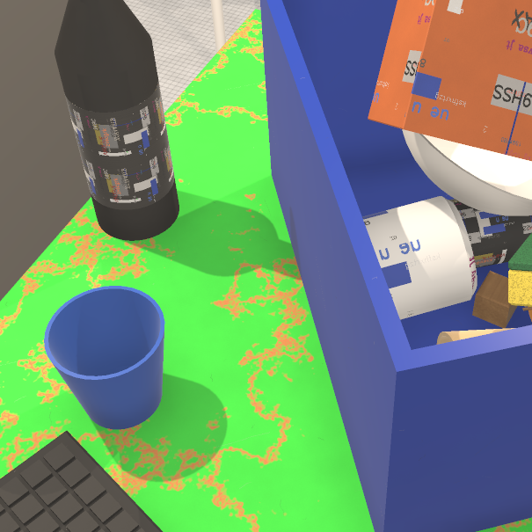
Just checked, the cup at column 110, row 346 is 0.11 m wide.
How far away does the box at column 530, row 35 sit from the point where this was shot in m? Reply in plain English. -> The depth is 0.94 m.
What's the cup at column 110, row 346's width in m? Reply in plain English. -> Based on your figure, 0.11 m.
